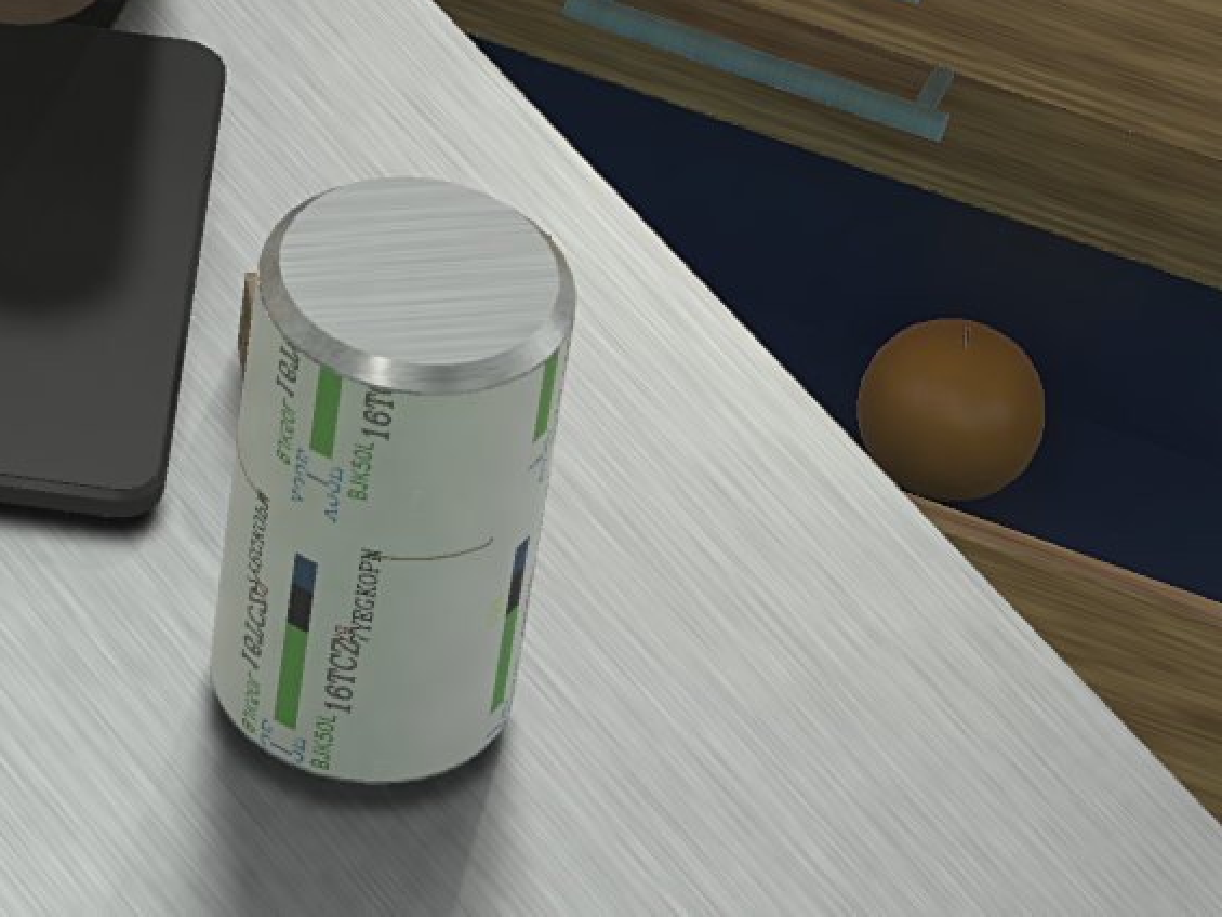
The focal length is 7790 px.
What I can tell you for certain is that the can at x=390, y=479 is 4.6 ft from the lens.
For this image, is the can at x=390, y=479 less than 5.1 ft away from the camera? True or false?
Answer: true
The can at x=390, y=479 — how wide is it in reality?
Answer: 0.2 ft
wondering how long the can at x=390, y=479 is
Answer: It's 0.4 ft long.
